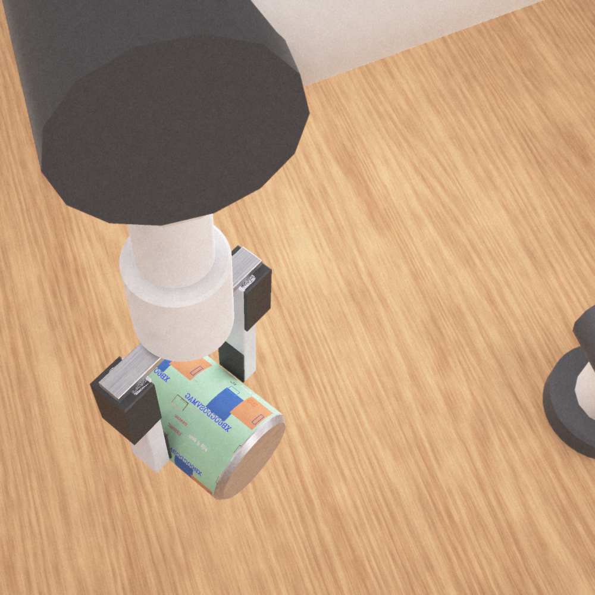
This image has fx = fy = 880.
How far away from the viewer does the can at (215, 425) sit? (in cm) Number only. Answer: 58.8
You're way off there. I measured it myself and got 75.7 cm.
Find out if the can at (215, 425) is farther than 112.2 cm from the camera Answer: No
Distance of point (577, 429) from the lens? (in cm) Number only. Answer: 117.3
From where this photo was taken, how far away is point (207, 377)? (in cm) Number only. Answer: 78.3
